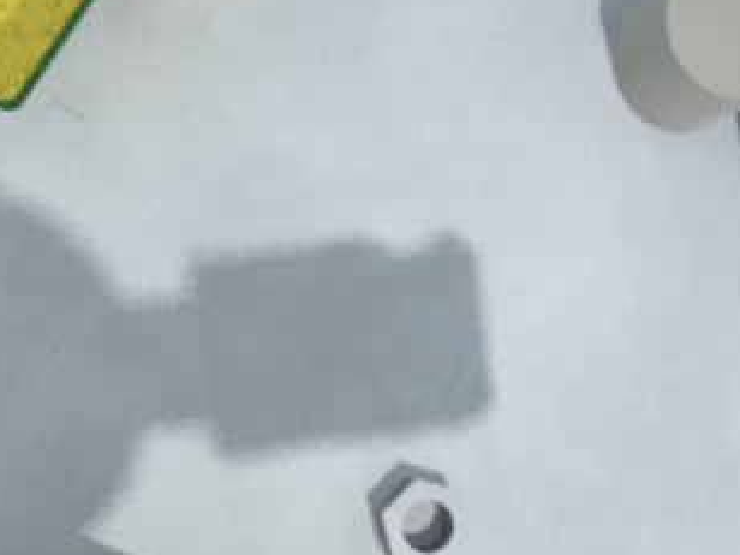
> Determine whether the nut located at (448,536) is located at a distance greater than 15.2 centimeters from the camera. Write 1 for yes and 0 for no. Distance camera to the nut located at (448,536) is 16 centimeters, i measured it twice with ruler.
1
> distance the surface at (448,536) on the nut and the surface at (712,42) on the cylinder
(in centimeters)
8.9 centimeters
